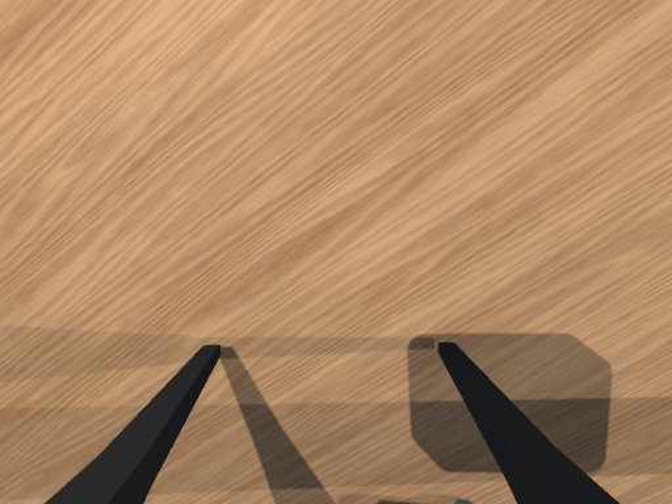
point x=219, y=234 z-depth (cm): 14.4
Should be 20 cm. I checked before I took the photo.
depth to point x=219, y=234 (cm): 20
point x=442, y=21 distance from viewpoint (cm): 17.1
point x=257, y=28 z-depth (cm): 17.3
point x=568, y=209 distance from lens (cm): 19.1
